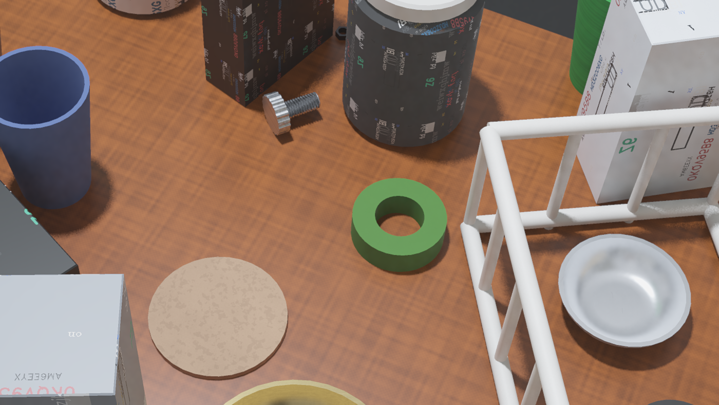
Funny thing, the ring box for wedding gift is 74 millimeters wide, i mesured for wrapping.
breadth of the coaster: 85 millimeters
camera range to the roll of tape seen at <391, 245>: 793 millimeters
